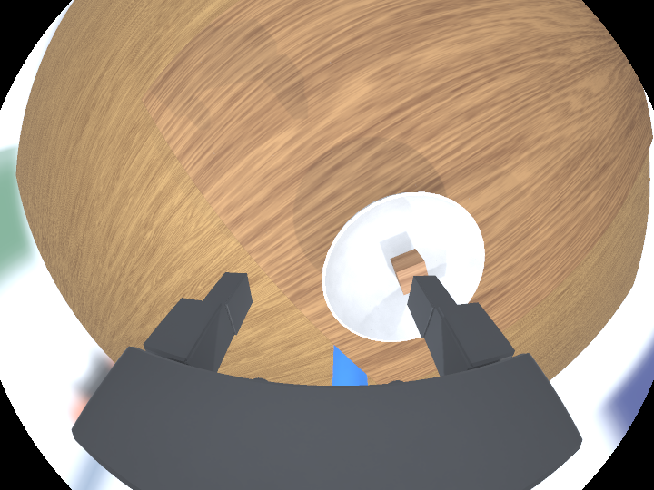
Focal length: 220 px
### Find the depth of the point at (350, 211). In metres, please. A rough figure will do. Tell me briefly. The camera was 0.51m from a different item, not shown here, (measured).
The depth is 0.26m.

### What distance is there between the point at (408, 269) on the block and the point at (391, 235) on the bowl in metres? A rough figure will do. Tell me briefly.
Looks like 0.05m.

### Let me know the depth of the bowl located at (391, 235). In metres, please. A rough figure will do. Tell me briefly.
It's 0.27m away.

